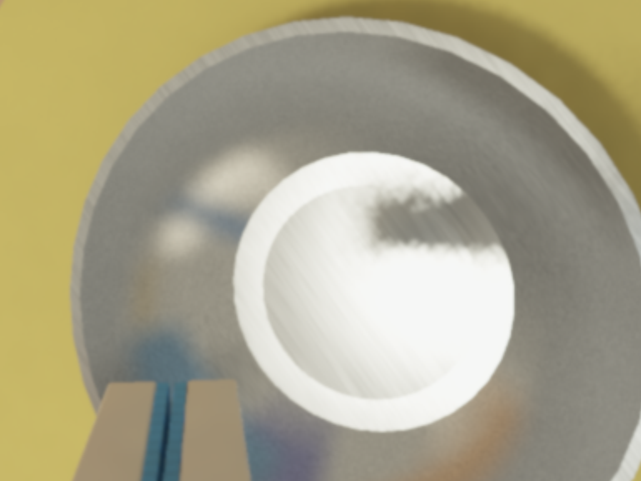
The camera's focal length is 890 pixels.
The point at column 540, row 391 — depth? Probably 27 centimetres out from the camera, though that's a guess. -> Roughly 22.2 centimetres
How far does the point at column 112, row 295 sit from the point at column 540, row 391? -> Roughly 11 centimetres
